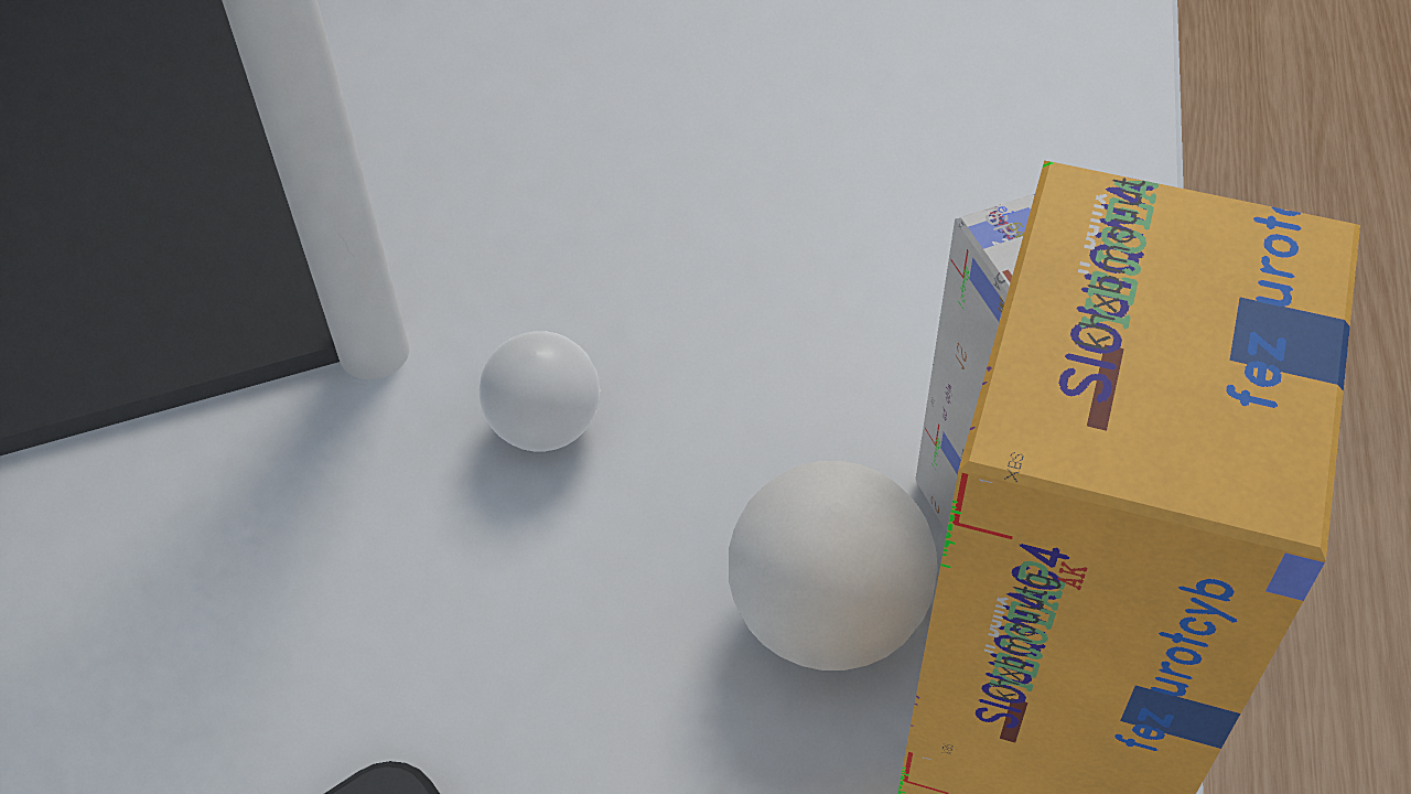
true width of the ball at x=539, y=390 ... 2.7 centimeters
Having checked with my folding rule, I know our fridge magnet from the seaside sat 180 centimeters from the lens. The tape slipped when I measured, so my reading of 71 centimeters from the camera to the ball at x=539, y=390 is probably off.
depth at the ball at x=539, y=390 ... 34.8 centimeters
